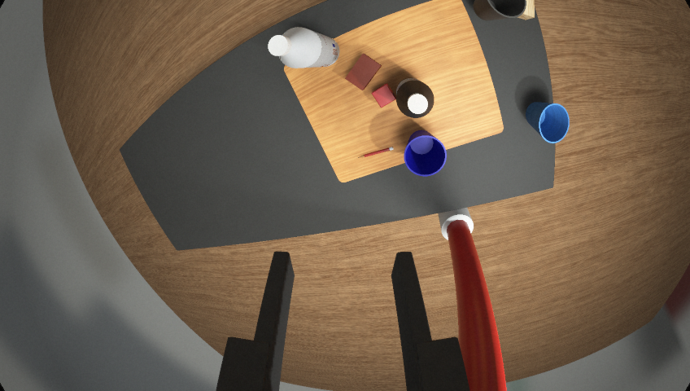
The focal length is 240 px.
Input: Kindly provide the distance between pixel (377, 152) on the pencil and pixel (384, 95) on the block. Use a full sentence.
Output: The segment joining pixel (377, 152) on the pencil and pixel (384, 95) on the block has a length of 14 cm.
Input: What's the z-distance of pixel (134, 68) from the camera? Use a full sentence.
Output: Pixel (134, 68) is at a depth of 119 cm.
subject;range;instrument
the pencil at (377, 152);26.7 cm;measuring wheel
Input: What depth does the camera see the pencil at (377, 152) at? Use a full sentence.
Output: The z-distance from the camera to the pencil at (377, 152) is 26.7 cm.
